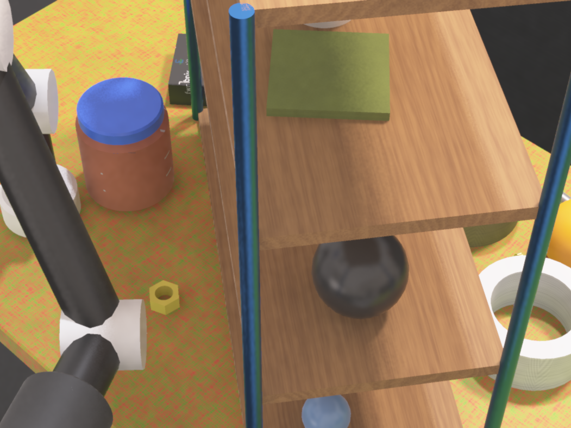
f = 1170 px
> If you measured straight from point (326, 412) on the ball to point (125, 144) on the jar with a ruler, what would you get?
31.5 cm
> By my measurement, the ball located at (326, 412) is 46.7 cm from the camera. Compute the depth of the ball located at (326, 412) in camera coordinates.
46.7 cm
